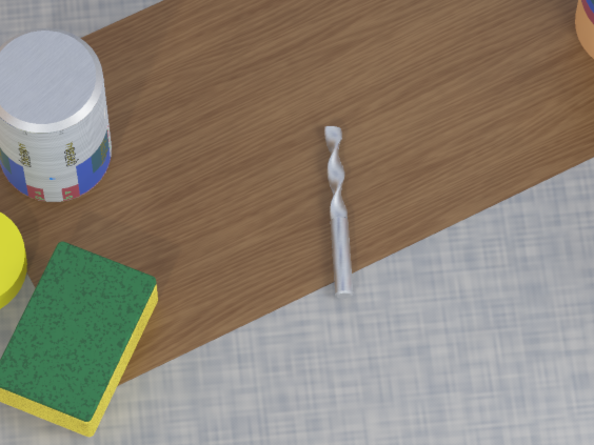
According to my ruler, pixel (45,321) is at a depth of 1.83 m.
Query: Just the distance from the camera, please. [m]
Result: 1.83 m
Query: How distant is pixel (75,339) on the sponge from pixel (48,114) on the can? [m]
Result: 0.14 m
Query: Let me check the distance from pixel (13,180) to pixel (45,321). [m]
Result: 0.11 m
